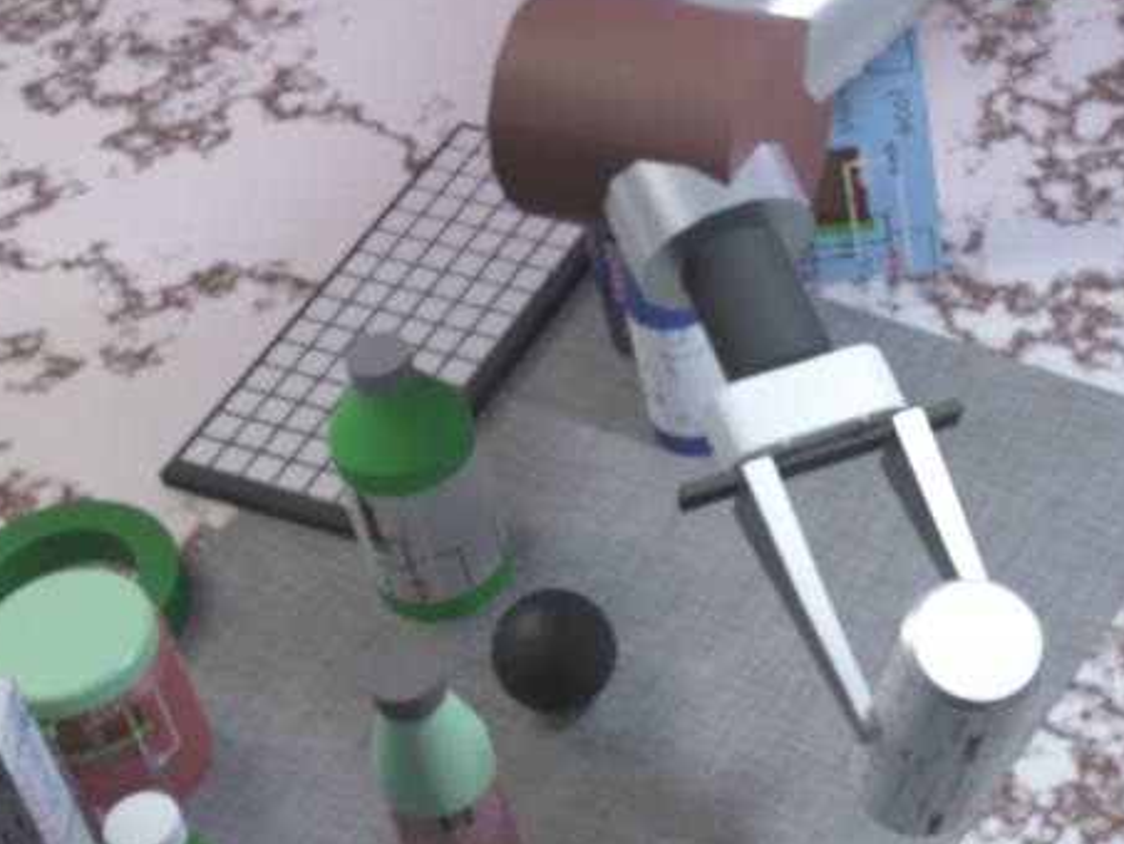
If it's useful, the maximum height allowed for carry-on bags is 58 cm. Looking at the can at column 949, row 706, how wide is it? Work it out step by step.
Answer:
Depth ~ 100.9 cm
Endpoints: (883, 677), (1007, 739)
Apparent size = sqrt((1007 - 883)**2 + (739 - 677)**2) = 139 px
Focal length ~ 2790 px
True size = depth * apparent size / focal length = 100.9 * 139 / 2790 = 5.0 cm
